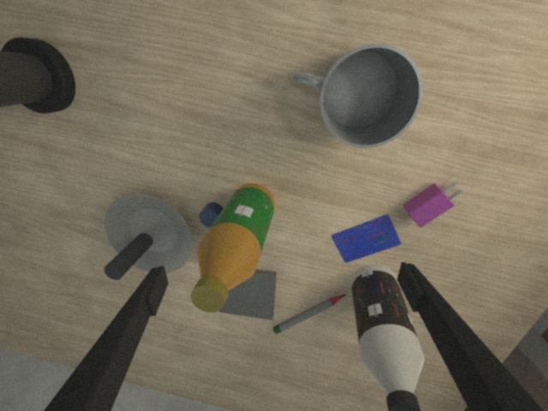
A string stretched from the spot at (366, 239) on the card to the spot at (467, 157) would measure 16.2 centimeters.
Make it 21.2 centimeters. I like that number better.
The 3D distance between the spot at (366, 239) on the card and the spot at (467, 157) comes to 16.2 centimeters.
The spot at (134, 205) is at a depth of 45.2 centimeters.
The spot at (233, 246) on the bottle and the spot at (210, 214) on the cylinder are 14.7 centimeters apart.
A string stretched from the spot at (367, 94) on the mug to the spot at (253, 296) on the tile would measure 35 centimeters.
